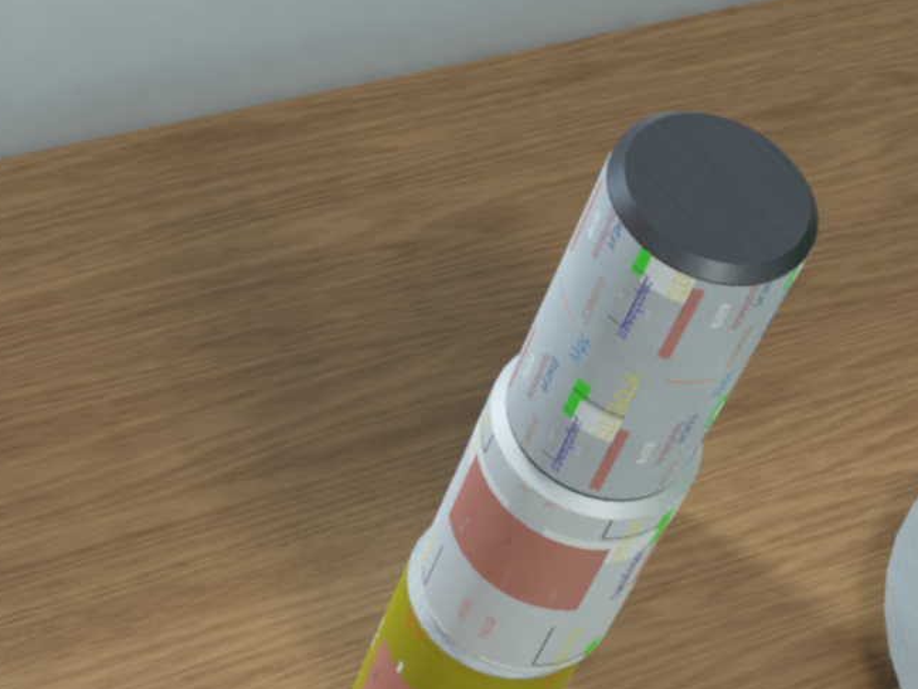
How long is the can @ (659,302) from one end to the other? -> About 13.1 cm
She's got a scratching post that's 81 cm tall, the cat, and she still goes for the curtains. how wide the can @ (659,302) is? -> About 6.4 cm
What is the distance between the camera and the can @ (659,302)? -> About 73.4 cm
